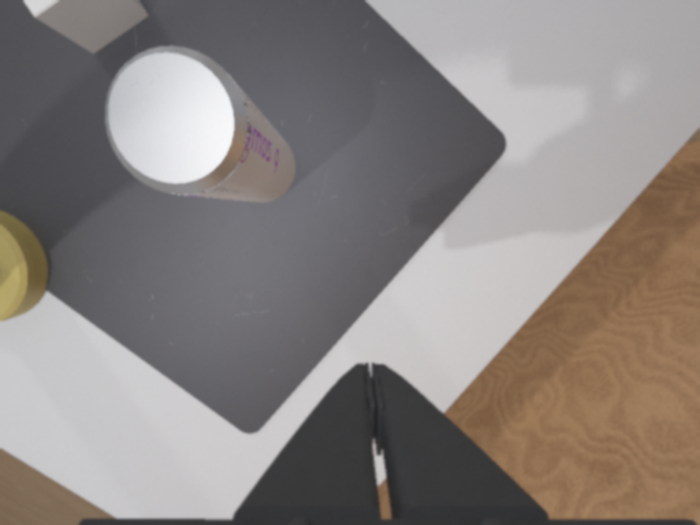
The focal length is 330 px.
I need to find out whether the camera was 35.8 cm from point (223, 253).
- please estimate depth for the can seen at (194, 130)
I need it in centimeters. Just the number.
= 12.1
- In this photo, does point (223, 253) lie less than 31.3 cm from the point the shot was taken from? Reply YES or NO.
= YES
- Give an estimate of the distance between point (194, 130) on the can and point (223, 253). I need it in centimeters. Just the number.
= 15.4
